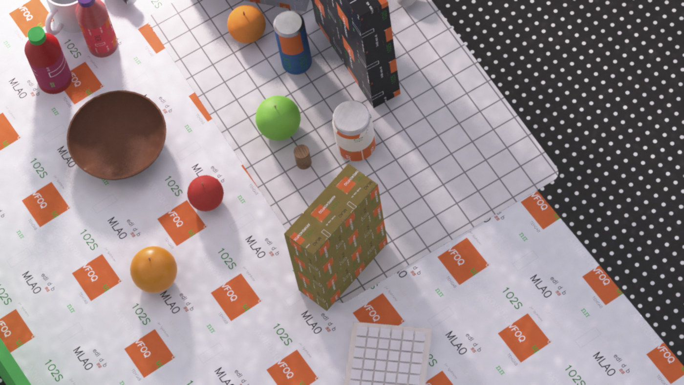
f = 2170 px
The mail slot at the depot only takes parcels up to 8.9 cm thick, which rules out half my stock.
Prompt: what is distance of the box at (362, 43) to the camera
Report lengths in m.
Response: 3.53 m

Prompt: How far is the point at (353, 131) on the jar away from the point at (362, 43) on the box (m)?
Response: 0.15 m

